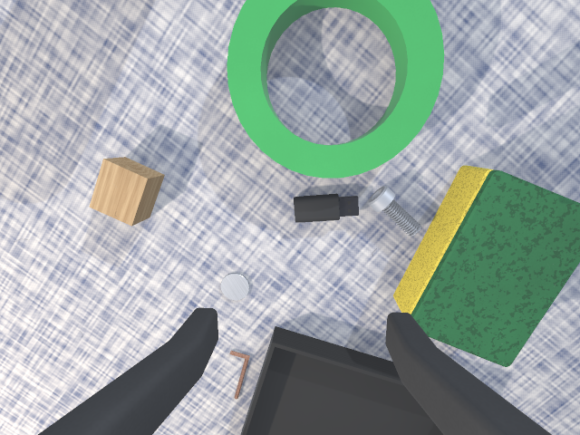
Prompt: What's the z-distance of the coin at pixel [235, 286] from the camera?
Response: 0.223 m, roughly.

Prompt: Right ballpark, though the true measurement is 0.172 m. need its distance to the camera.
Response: I'll go with the given 0.172 m.

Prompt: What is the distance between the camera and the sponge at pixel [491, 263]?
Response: 0.13 m.

